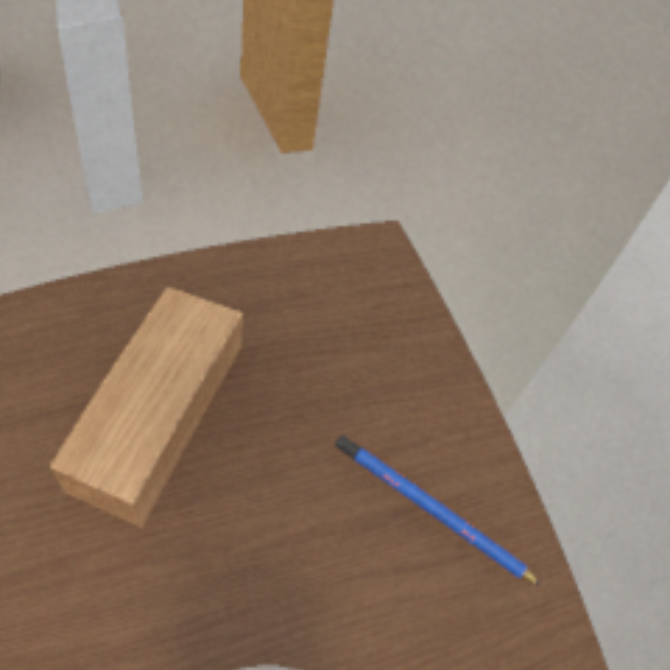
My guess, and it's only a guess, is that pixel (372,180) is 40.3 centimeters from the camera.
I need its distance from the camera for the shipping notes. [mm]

1756 mm.

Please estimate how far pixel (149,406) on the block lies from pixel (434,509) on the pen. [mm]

167 mm.

